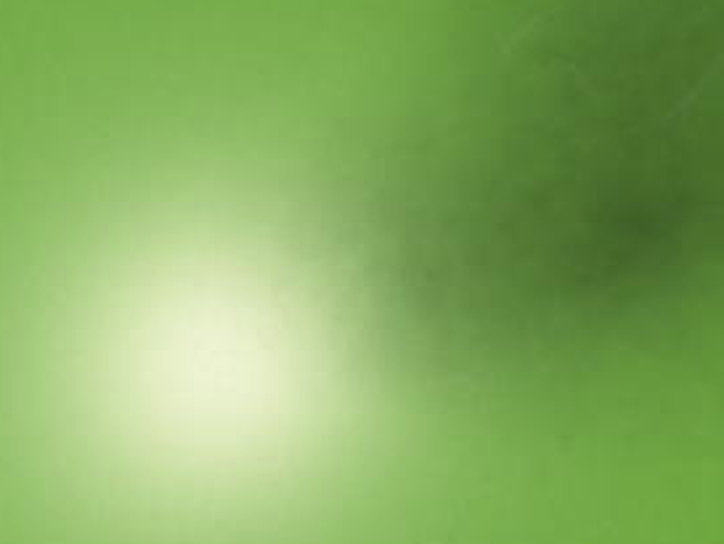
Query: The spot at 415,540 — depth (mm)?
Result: 251
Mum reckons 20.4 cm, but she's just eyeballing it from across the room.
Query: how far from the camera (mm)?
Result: 251
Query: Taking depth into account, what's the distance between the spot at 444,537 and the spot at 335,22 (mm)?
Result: 155
